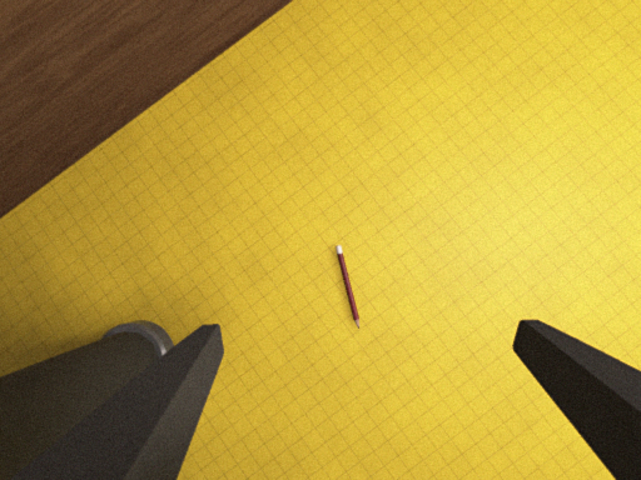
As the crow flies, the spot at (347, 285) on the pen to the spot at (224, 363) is 7 inches.
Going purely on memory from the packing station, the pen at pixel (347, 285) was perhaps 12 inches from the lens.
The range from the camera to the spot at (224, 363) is 13 inches.
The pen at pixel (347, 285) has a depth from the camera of 13 inches.
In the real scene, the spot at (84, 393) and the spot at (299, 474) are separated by 9 inches, point to point.
